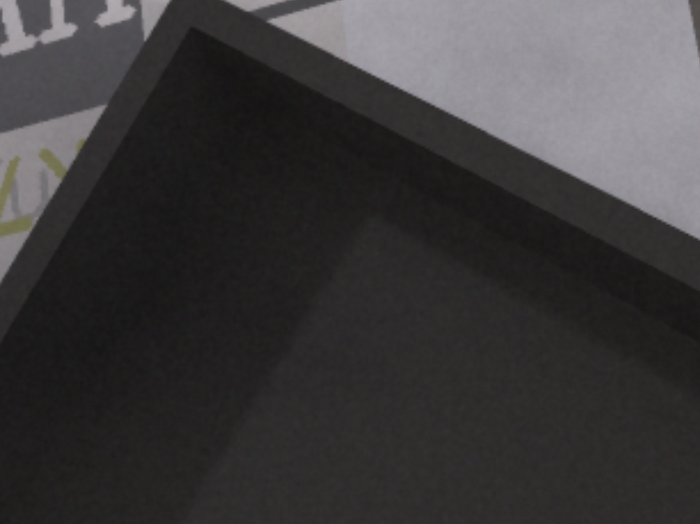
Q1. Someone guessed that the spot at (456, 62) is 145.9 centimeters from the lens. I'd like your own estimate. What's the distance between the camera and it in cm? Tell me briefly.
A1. Roughly 22.7 centimeters.

